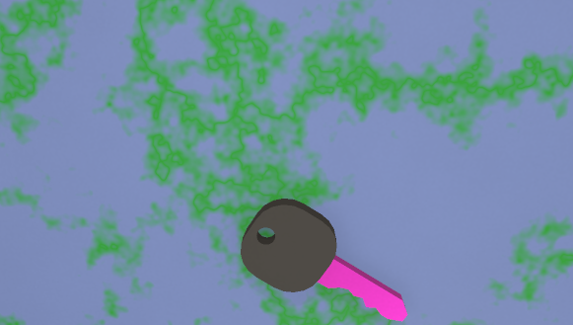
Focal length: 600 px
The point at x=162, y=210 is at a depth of 13.1 centimeters.
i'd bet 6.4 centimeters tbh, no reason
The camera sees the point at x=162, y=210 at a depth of 13.1 centimeters.
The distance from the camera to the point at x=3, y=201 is 13.2 centimeters.
